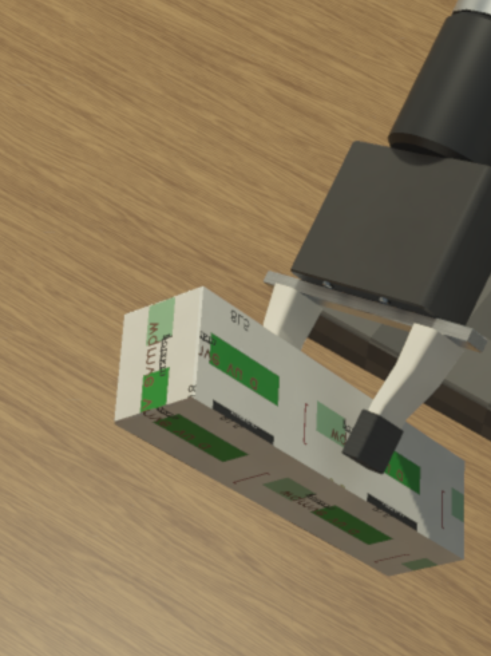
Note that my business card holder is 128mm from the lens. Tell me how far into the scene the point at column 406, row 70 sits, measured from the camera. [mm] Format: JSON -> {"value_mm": 2128}
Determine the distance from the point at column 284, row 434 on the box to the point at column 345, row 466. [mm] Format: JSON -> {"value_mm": 41}
